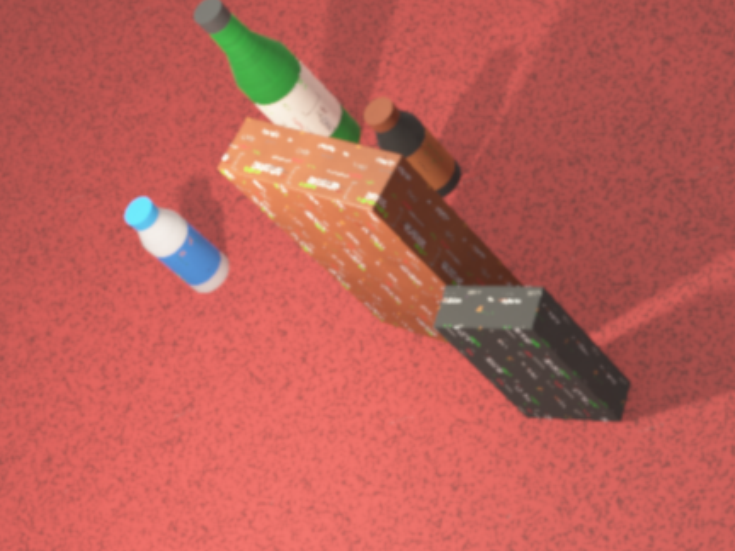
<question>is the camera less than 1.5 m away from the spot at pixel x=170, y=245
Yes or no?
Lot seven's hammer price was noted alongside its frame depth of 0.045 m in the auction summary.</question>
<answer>No.</answer>
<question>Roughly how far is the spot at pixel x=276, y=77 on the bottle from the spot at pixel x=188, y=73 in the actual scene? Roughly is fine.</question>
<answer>0.3 m.</answer>
